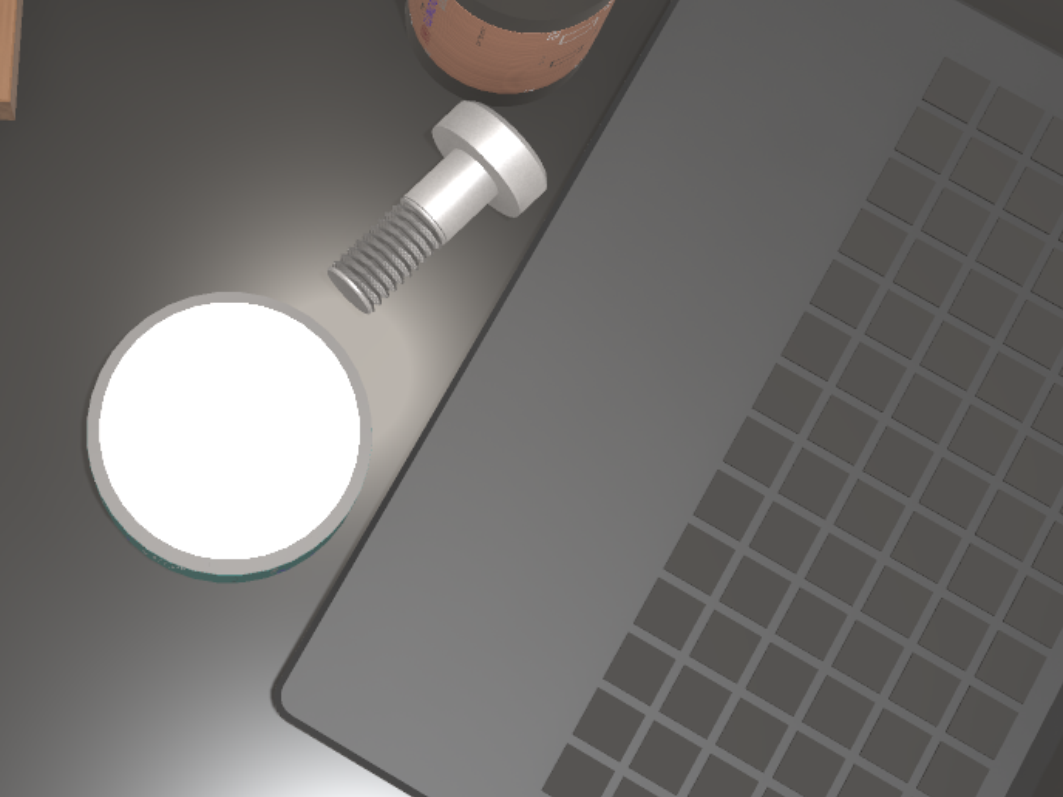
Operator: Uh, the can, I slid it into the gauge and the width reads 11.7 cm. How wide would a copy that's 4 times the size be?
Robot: Going by the figure you gave, it's 46.8 cm.
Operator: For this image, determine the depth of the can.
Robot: 100.5 cm from the camera.
